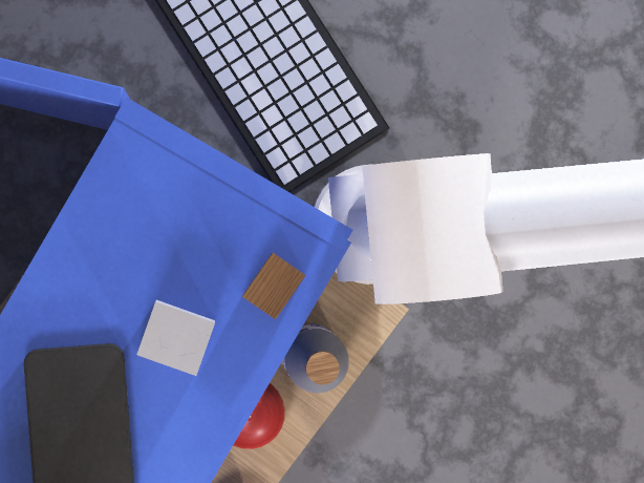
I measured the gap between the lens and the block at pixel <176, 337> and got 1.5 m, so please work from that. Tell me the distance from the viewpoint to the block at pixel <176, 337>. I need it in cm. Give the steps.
Distance = 150.0 cm, as given
Answer: 150.0 cm
